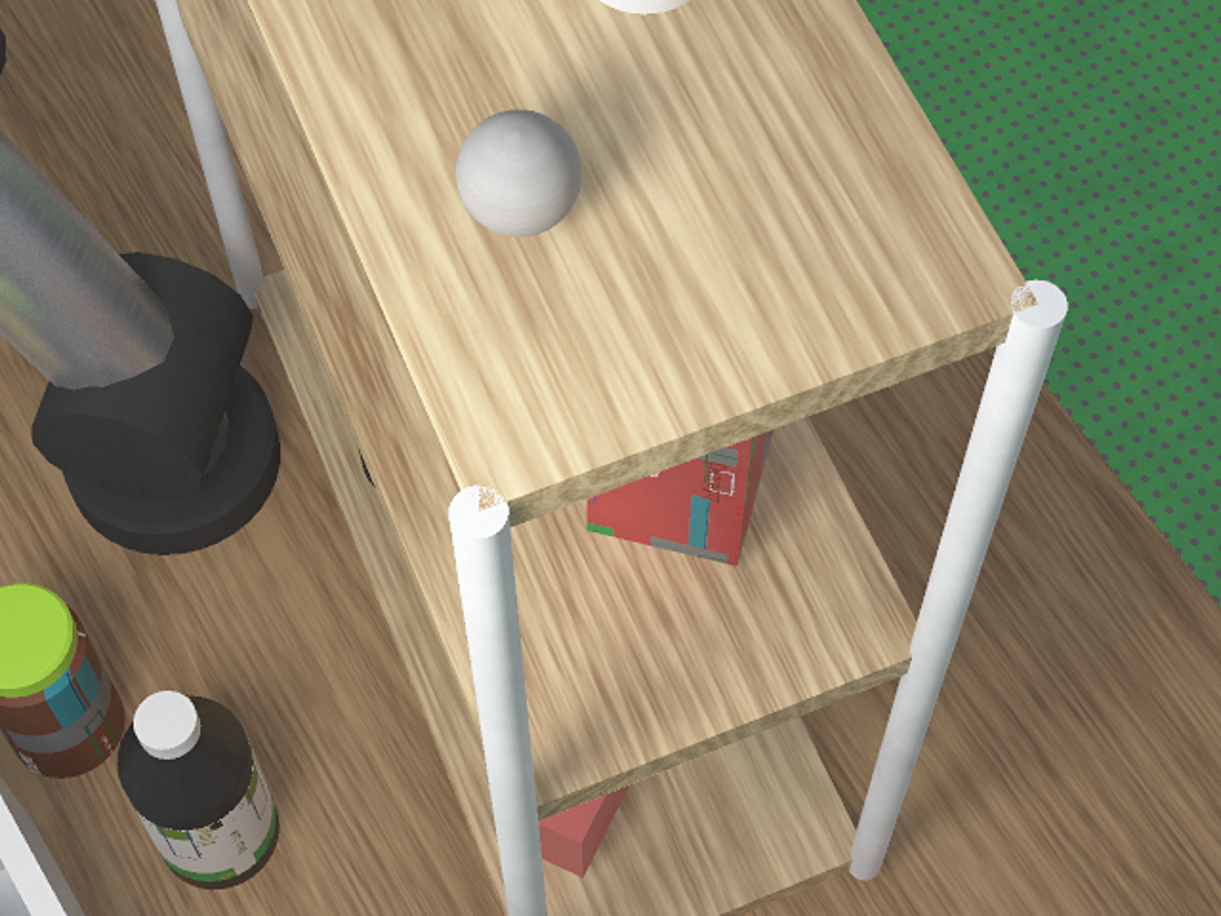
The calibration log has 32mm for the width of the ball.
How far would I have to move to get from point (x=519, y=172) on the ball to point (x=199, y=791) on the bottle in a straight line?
423mm
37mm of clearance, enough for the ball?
yes
